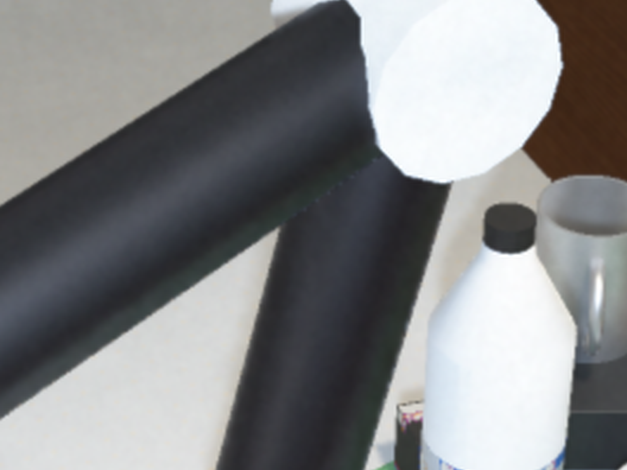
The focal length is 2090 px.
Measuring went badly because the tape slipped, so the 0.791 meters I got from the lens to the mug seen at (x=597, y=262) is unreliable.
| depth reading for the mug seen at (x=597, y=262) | 1.323 meters |
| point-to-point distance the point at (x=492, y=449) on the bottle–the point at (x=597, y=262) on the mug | 0.165 meters |
